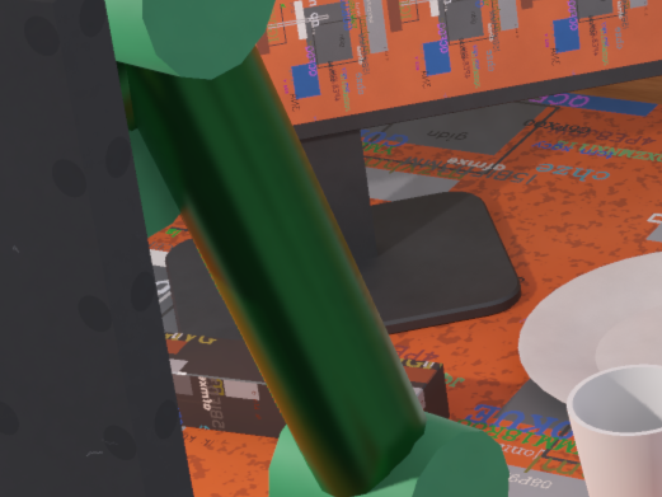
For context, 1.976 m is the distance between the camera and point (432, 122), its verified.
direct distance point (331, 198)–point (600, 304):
0.196 m
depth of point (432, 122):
1.976 m
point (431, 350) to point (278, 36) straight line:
0.218 m
